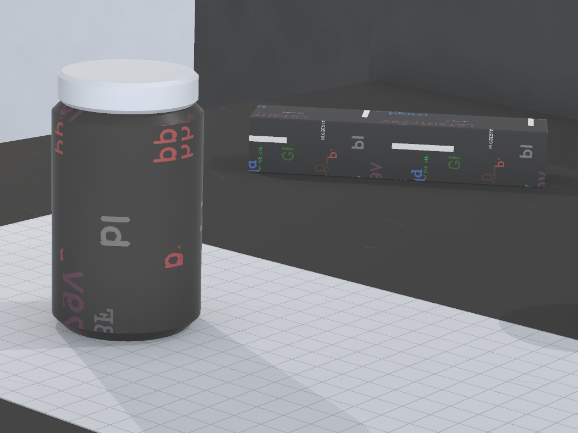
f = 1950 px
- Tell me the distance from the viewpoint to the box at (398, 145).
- About 1296 mm
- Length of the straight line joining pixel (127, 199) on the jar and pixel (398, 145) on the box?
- About 398 mm
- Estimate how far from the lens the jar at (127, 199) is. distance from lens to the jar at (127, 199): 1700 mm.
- 1700 mm
